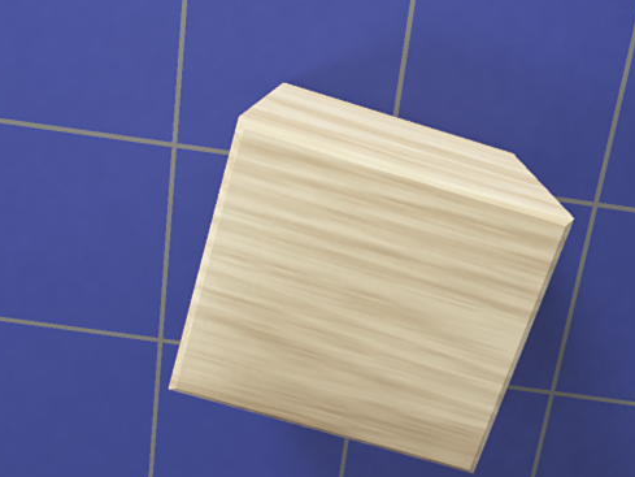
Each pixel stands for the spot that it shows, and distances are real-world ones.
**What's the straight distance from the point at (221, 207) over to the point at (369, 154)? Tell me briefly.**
Straight-line distance, the point at (221, 207) to the point at (369, 154): 2.8cm.

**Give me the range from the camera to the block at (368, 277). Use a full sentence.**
Along the camera's viewing axis, the block at (368, 277) is 13.2cm out.

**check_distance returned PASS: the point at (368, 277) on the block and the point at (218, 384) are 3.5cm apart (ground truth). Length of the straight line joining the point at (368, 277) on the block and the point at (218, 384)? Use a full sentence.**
Going straight from the point at (368, 277) on the block to the point at (218, 384) covers 3.5cm.

